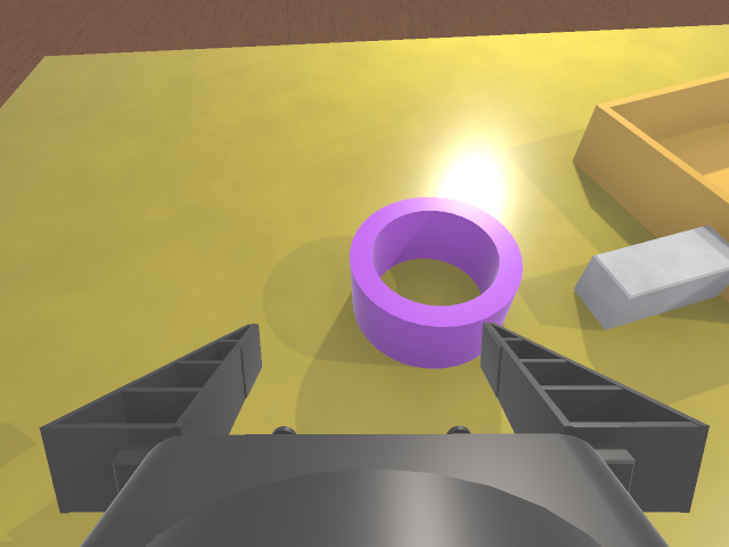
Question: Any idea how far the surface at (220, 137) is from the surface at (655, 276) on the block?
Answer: 38.1 centimeters

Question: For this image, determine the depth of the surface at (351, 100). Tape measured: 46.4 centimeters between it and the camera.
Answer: 46.4 centimeters

